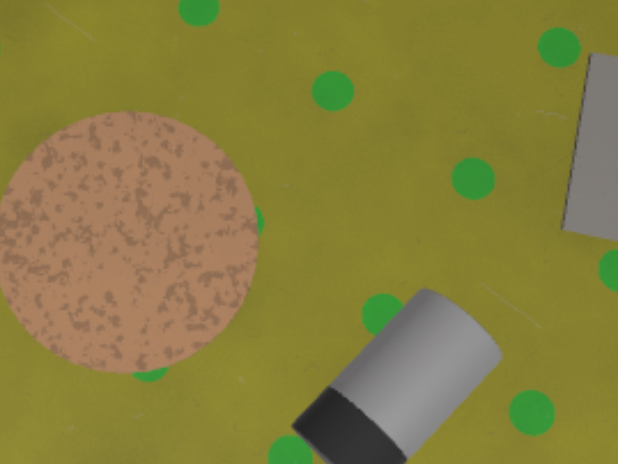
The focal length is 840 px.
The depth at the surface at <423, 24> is 31.5 centimetres.
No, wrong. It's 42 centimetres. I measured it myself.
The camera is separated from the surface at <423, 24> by 42 centimetres.
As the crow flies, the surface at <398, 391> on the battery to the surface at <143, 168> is 15.2 centimetres.
